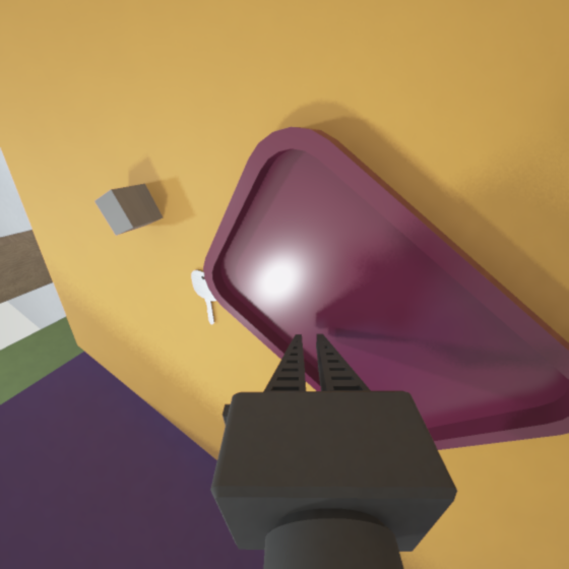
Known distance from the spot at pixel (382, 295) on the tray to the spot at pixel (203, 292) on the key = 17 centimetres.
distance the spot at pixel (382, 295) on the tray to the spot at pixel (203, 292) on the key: 17 centimetres
